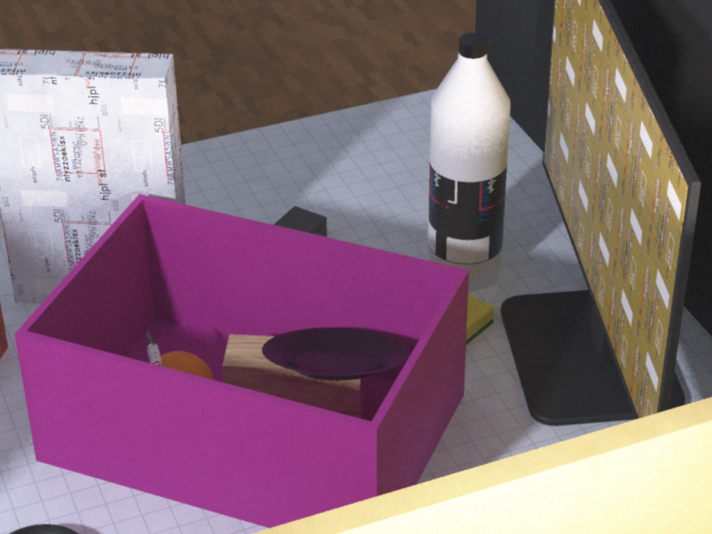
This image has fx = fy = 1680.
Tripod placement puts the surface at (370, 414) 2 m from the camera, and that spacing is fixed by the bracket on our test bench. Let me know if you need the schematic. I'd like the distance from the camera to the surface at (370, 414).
2 m
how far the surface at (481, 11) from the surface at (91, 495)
About 1.04 m
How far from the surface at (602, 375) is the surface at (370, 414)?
About 0.29 m
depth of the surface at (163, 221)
About 2.04 m
